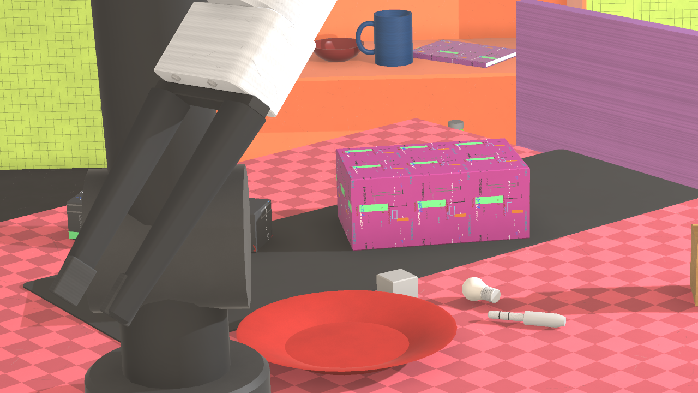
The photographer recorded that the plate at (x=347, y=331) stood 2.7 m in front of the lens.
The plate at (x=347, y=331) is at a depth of 2.7 m.
